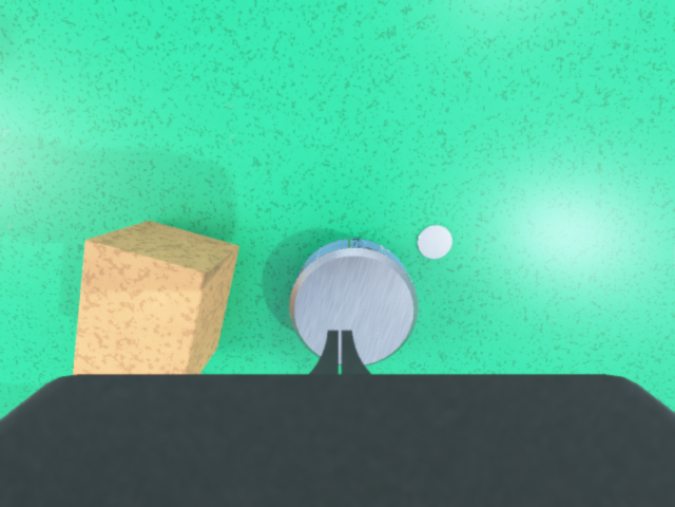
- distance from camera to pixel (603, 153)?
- 0.225 metres
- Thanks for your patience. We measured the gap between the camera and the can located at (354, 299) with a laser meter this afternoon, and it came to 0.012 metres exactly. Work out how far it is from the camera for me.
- That 0.012 metres doesn't fit this picture. I'd estimate 0.218 metres.
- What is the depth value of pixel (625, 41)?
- 0.207 metres
